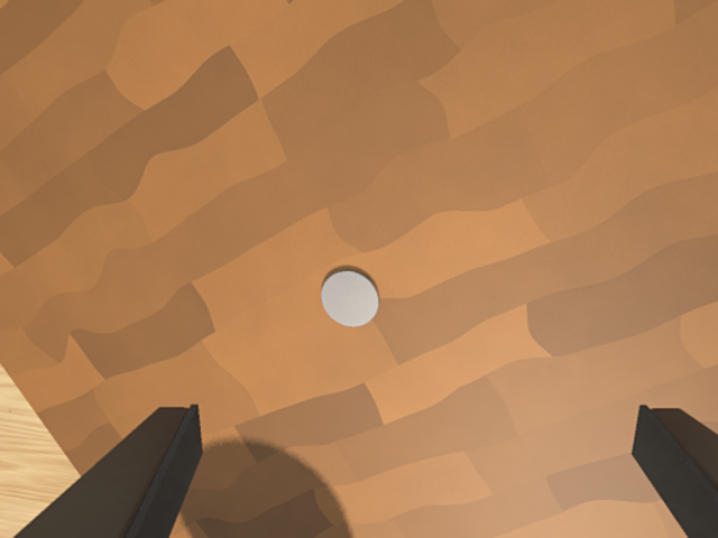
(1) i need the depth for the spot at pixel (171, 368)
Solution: 27 centimeters from the camera.
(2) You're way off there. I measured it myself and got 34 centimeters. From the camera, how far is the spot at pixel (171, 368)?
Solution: It's 34 centimeters away.
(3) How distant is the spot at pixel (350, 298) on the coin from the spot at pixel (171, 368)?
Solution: 12 centimeters
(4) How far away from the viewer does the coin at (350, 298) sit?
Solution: 29 centimeters from the camera.
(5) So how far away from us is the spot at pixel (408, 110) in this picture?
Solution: It's 26 centimeters away.
